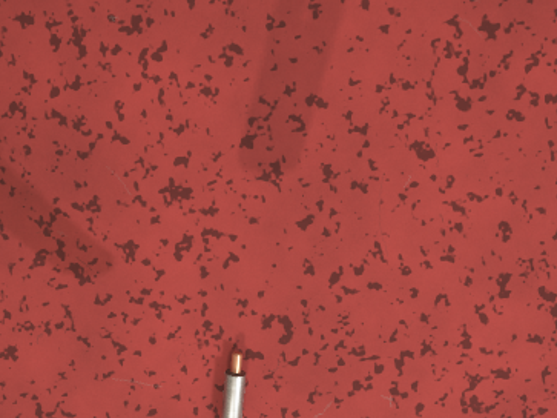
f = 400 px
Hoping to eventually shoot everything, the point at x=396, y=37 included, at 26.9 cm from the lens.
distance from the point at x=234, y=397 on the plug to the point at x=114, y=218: 11.2 cm.
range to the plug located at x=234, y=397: 19.8 cm.
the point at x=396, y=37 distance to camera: 22.2 cm.
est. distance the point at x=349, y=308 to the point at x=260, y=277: 5 cm.
